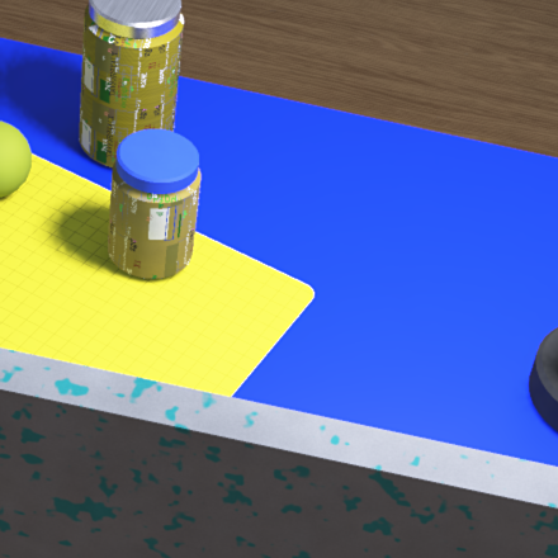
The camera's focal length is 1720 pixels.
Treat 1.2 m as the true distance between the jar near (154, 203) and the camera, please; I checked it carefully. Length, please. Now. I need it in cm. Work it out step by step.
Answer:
Distance from the camera = 120.0 cm, as given
Edges: (149, 278), (159, 130)
Span in pixels = √((159 − 149)² + (278 − 130)²) = 148 px
Physical span = distance from the camera × span in pixels / focal length = 120.0 × 148 / 1720 = 10.3 cm
